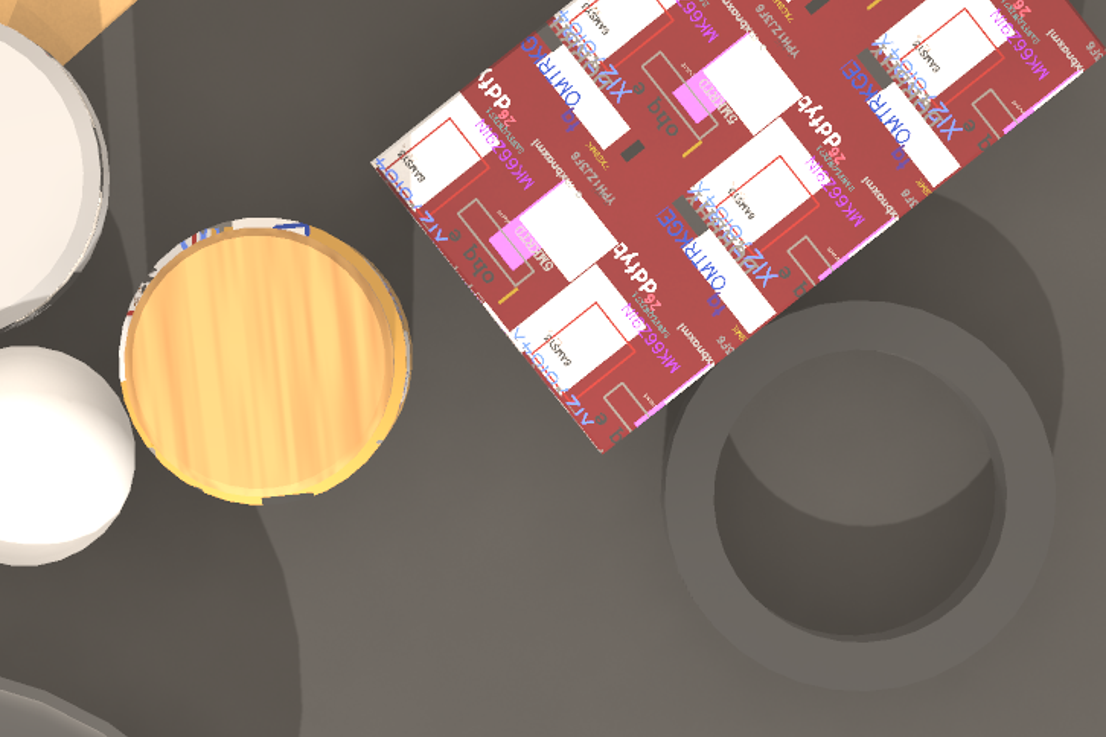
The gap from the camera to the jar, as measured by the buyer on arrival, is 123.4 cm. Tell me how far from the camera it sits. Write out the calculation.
Distance from the camera ≈ 123.4 cm (given)
So the depth is 123.4 cm.
